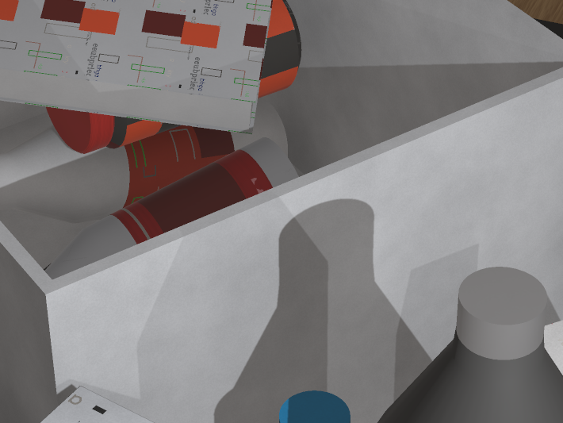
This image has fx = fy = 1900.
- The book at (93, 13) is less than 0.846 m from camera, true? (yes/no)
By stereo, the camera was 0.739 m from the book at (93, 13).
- yes
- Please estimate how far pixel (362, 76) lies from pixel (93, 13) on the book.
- 0.126 m
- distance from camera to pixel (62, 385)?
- 0.599 m
